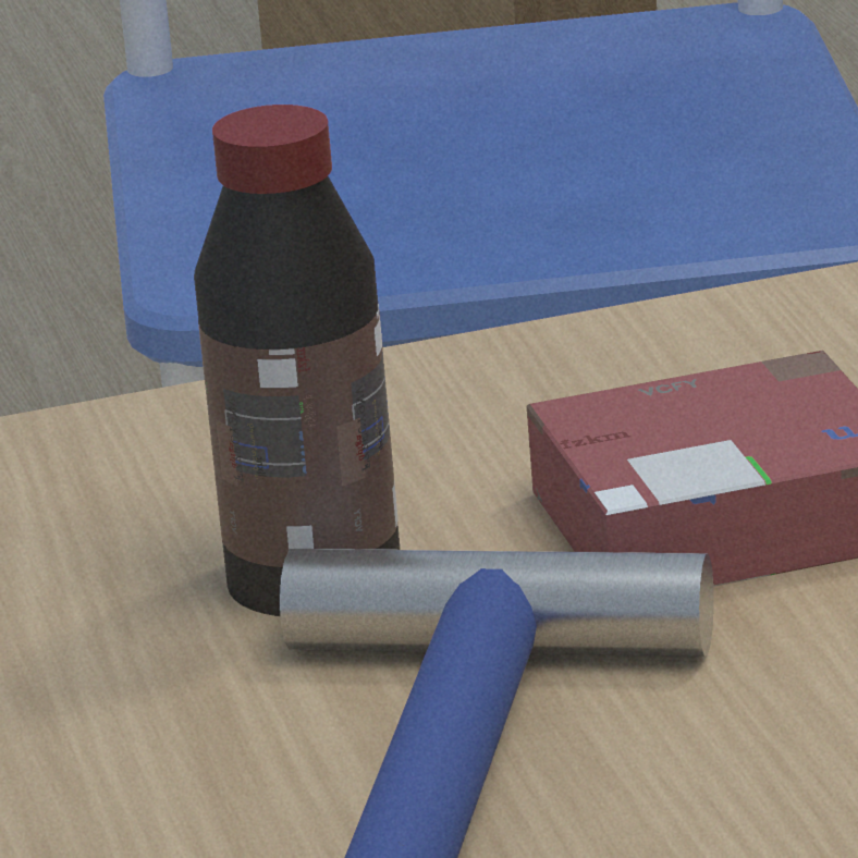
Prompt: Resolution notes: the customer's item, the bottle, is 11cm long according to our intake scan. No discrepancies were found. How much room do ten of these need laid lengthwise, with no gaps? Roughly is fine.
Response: 110cm

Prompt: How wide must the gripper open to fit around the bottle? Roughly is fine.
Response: 4cm

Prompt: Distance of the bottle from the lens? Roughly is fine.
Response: 111cm

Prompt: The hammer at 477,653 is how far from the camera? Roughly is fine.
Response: 107cm

